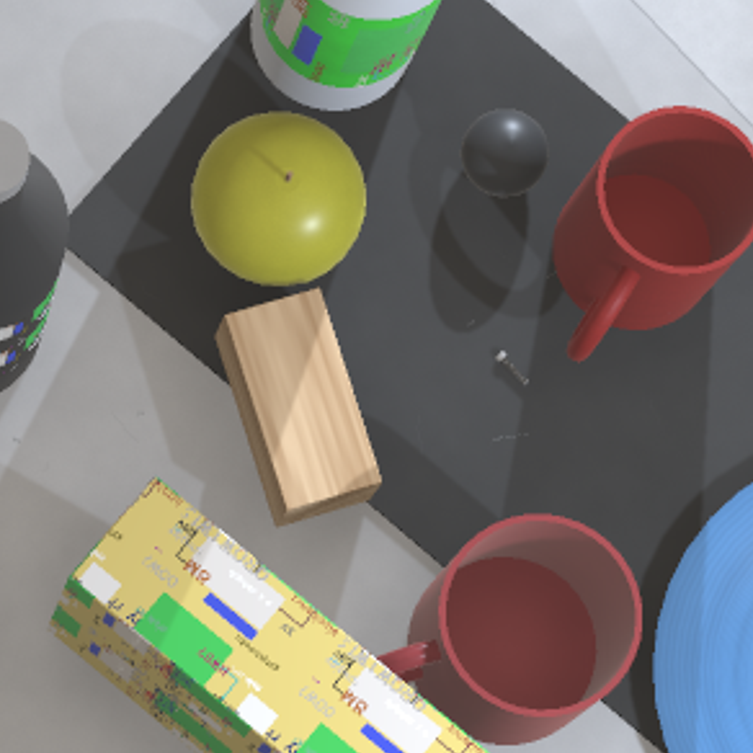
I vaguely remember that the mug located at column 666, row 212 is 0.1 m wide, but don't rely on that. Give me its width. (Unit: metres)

0.07

